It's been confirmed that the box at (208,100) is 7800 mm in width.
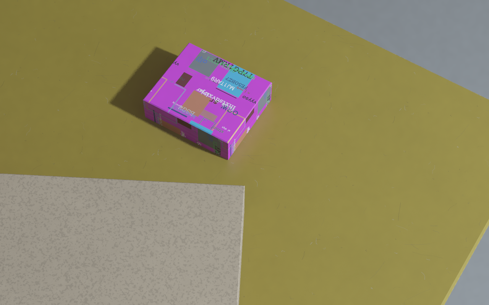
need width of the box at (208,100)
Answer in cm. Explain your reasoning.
7800 mm can't be right, so I'll go by the picture.
Distance ≈ 80.7 cm
Edge pixels: (162, 76), (253, 123)
Span in the image = √((253 − 162)² + (123 − 76)²) = 102 px
Focal length ≈ 920 px
Actual span = distance × span in the image / focal length = 80.7 × 102 / 920 = 8.9 cm
